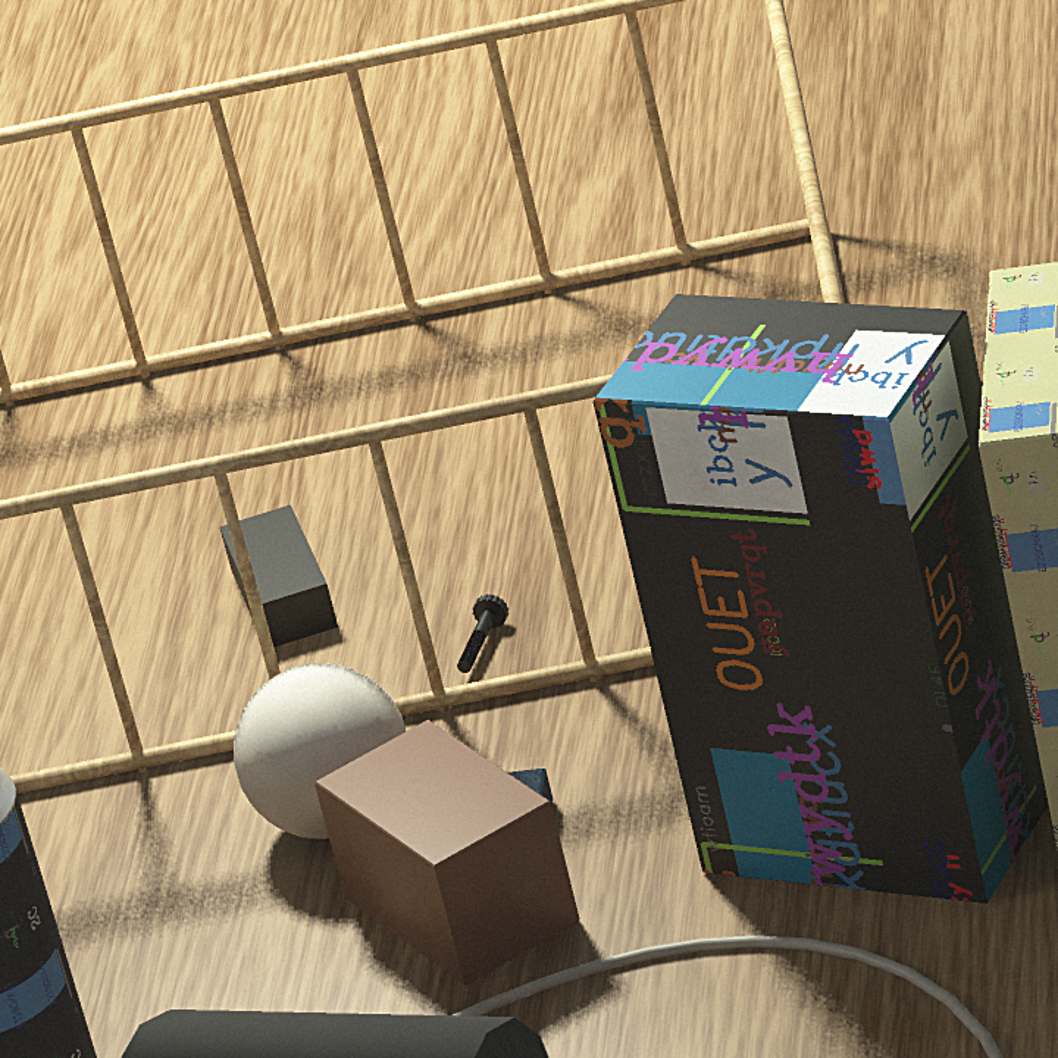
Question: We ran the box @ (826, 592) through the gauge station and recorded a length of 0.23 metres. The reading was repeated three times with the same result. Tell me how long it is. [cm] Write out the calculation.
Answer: Physical span = 23.0 cm, as given
So the length is 23.0 cm.
